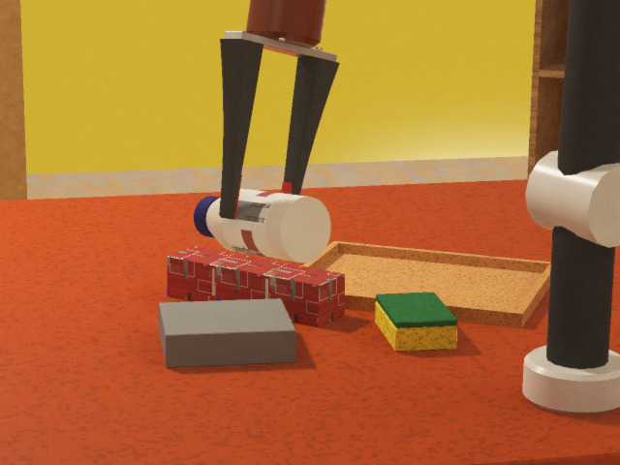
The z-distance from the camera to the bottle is 1.061 meters.
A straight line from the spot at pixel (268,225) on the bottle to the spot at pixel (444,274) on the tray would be 0.647 meters long.
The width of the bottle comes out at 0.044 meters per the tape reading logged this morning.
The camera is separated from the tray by 1.683 meters.
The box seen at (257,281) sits 1.539 meters from the camera.
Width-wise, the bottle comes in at 0.044 meters.
